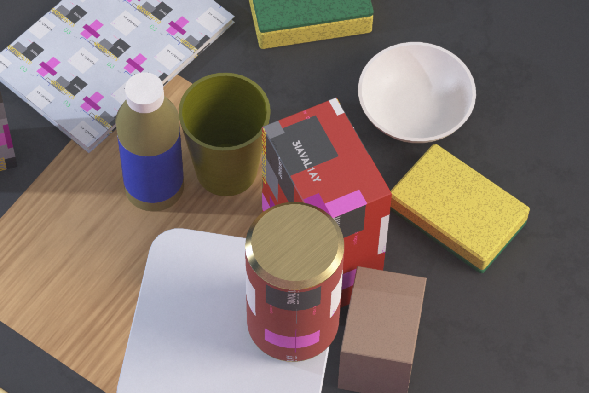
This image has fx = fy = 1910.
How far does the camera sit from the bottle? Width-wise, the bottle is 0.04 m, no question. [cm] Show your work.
Real size: about 4.0 cm (your figure)
Endpoints: (118, 144), (180, 138)
Apparent size = sqrt((180 - 118)^2 + (144 - 138)^2) = 62 px
Distance = focal length * real size / apparent size = 1910 * 4.0 / 62 = 123.2 cm
